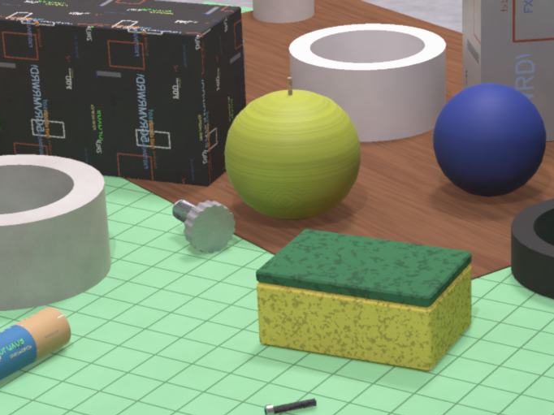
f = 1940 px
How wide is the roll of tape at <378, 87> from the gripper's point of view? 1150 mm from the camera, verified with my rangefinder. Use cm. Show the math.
Distance = 115.0 cm (from the question)
Opposite edges: (292, 82), (445, 82)
Span in the image = 445 - 292 = 153 px
Actual span = distance * span in the image / focal length = 115.0 * 153 / 1940 = 9.1 cm
